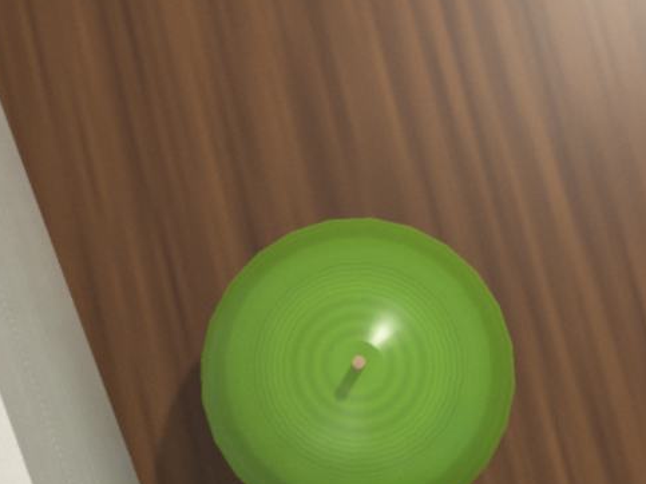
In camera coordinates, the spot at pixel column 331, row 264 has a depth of 30.8 centimeters.
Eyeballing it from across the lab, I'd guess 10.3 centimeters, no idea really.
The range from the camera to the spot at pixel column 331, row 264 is 30.8 centimeters.
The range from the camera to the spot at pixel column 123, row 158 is 37.1 centimeters.
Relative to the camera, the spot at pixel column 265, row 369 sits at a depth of 30.3 centimeters.
